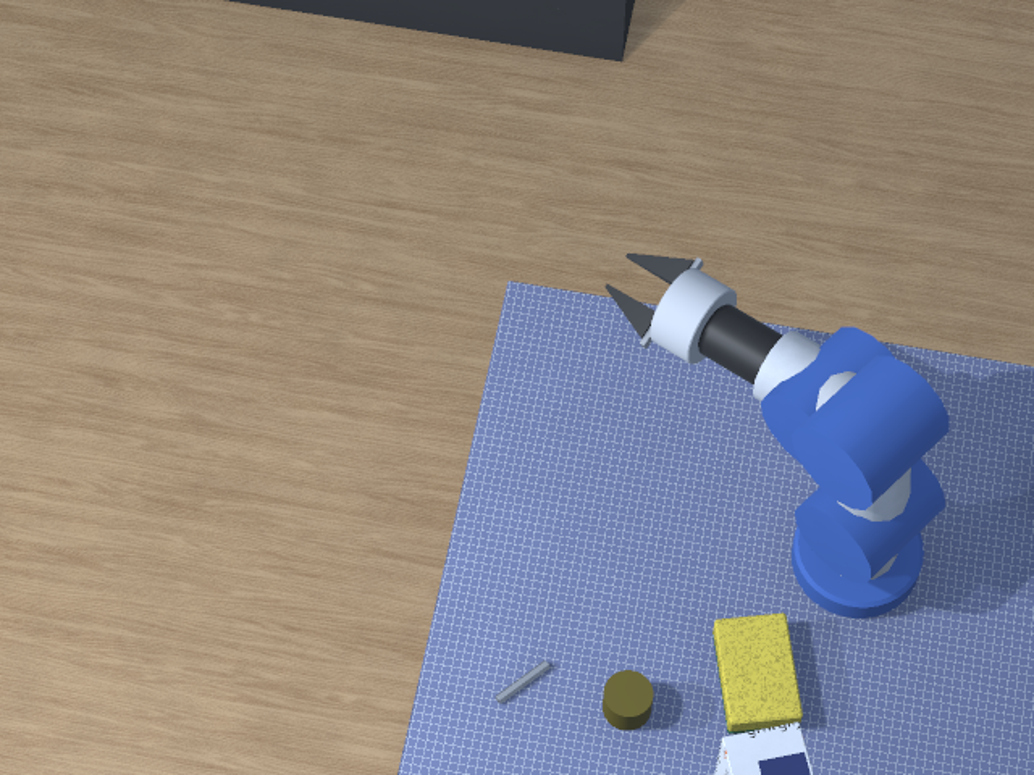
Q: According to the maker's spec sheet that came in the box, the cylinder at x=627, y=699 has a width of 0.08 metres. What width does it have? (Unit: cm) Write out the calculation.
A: Physical span = 8.0 cm, as given
So the width is 8.0 cm.
